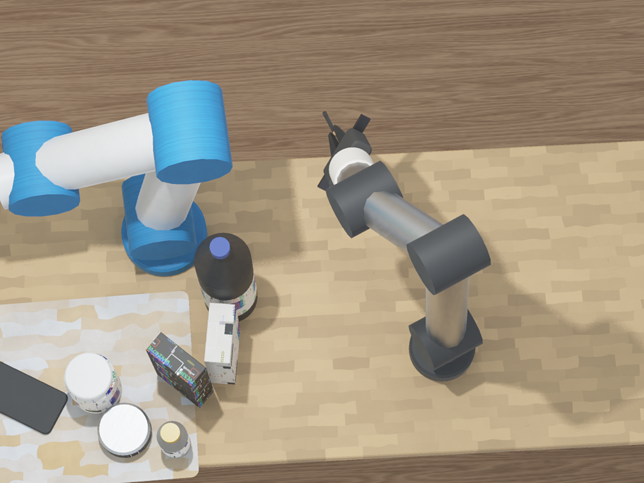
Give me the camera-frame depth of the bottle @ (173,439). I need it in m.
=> 2.82 m
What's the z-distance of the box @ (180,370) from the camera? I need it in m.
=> 2.76 m
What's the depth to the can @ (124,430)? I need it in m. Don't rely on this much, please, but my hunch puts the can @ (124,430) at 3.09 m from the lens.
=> 2.9 m
